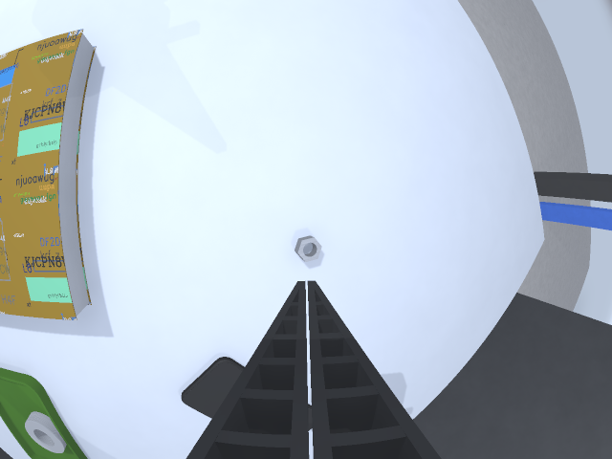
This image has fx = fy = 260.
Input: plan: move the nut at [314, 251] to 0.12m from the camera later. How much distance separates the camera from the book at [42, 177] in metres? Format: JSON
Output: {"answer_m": 0.12}
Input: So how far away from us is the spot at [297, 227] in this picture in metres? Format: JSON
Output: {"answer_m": 0.226}
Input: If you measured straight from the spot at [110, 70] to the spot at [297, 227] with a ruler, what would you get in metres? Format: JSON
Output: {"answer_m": 0.22}
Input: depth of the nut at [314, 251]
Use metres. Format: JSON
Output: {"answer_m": 0.228}
